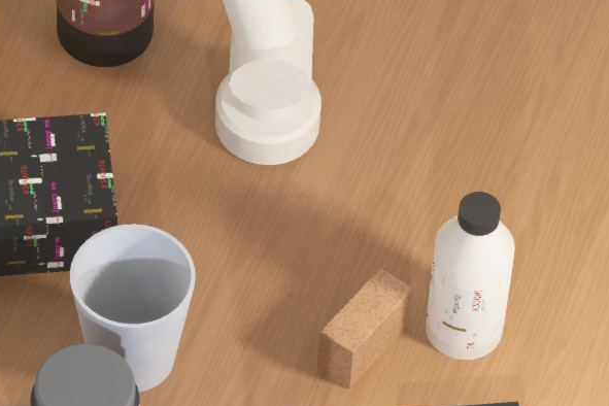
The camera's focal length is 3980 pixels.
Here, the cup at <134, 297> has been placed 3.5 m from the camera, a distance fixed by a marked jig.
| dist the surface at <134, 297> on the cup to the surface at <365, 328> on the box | 0.21 m |
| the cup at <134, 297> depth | 3.5 m |
